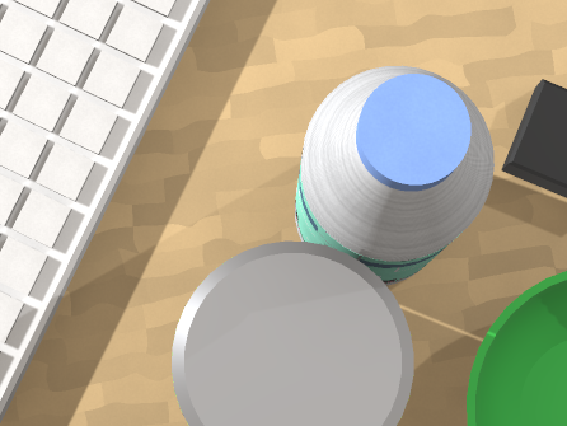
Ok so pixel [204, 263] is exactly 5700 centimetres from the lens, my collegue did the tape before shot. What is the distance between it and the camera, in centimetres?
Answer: That 5700 centimetres doesn't fit this picture. I'd estimate 61.1 centimetres.
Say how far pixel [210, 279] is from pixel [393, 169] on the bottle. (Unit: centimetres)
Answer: 9.1 centimetres.
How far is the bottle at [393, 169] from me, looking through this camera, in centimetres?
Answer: 43.4 centimetres.
